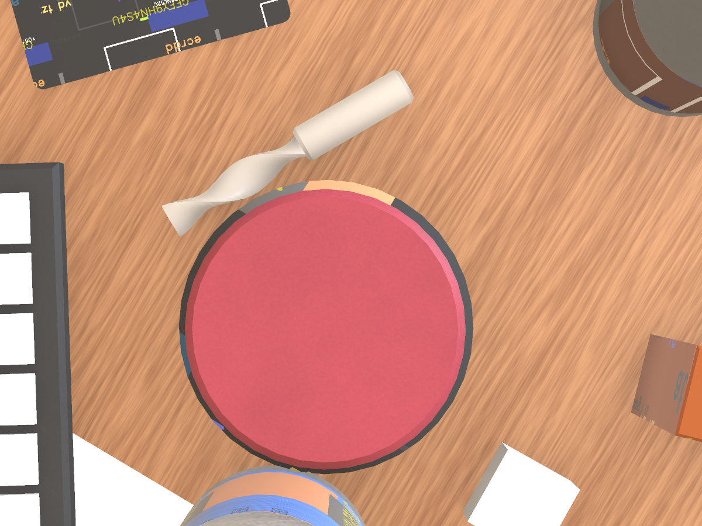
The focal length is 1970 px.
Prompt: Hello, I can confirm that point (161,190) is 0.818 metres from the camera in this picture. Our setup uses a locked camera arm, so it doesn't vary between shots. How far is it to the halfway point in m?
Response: Going by the figure you gave, it's 0.409 m.

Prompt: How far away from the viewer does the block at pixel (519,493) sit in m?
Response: The distance between the lens and the block at pixel (519,493) is 0.785 m.

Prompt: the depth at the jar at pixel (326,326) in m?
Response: Relative to the camera, the jar at pixel (326,326) sits at a depth of 0.637 m.

